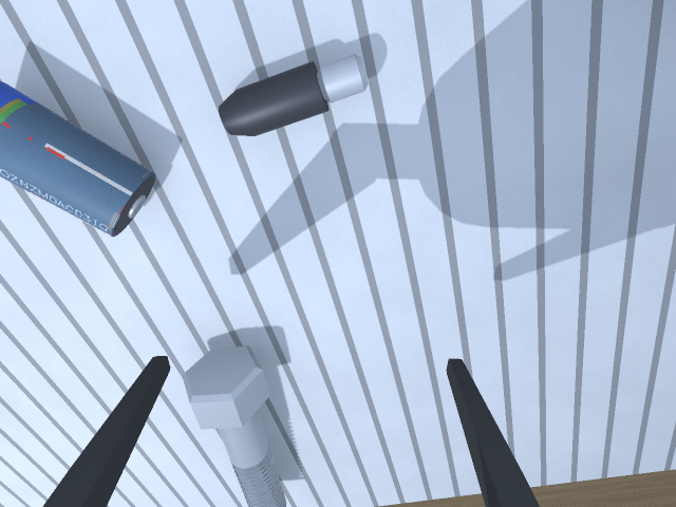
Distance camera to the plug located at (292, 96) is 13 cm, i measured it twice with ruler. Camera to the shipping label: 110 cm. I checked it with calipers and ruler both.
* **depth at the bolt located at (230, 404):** 17.8 cm
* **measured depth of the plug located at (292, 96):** 13 cm
